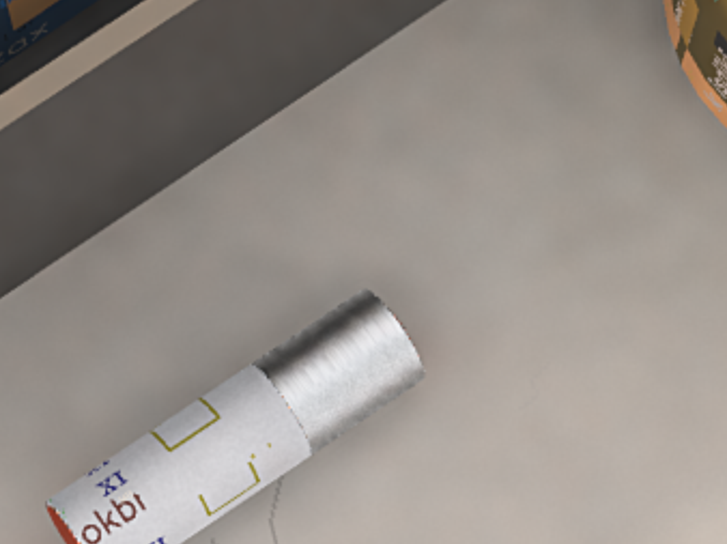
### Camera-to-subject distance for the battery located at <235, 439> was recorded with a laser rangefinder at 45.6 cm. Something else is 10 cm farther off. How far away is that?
55.6 cm

